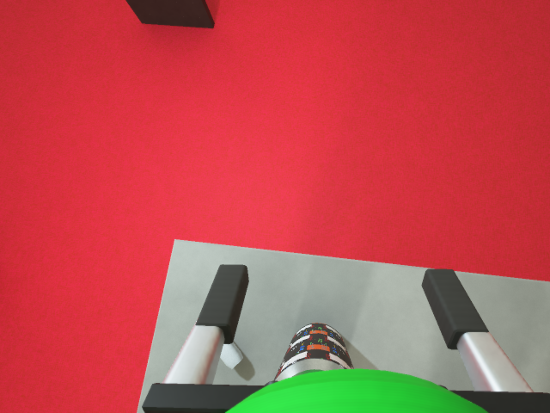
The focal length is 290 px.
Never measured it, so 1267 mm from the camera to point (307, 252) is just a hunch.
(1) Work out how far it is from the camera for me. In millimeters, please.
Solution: around 1171 mm
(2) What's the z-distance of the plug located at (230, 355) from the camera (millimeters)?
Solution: around 272 mm
